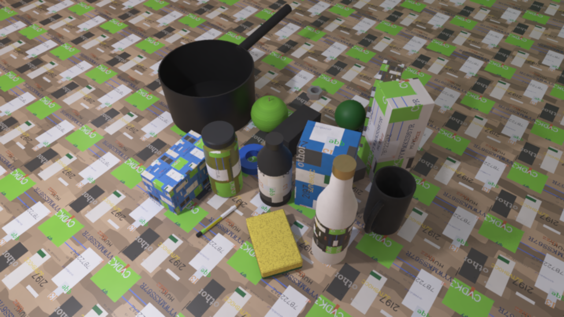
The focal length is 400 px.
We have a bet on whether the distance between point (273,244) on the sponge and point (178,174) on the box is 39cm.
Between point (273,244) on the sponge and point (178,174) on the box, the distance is 21cm.
